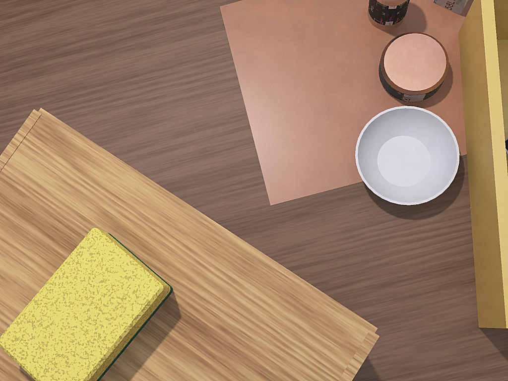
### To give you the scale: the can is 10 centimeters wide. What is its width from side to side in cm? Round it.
10

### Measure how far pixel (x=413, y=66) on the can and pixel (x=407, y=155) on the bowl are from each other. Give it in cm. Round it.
13

